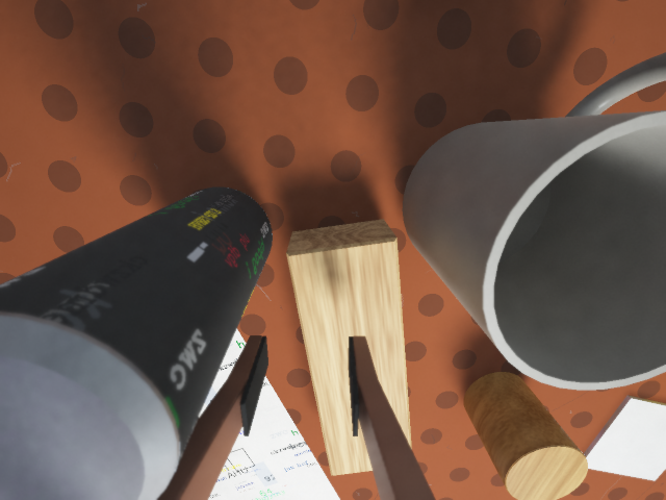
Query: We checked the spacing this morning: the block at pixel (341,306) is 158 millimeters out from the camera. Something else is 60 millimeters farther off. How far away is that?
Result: 218 millimeters
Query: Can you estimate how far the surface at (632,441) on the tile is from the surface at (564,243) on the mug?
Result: 206 millimeters
